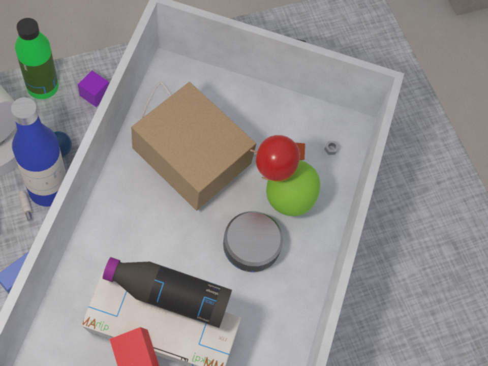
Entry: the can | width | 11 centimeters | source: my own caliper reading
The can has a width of 11 centimeters.
